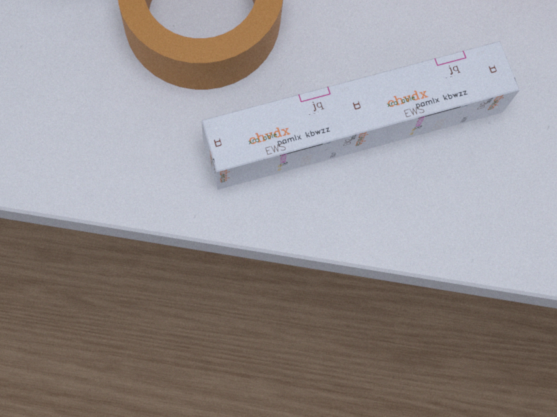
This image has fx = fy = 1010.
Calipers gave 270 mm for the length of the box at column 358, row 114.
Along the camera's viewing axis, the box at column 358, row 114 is 846 mm out.
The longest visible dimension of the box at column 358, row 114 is 270 mm.
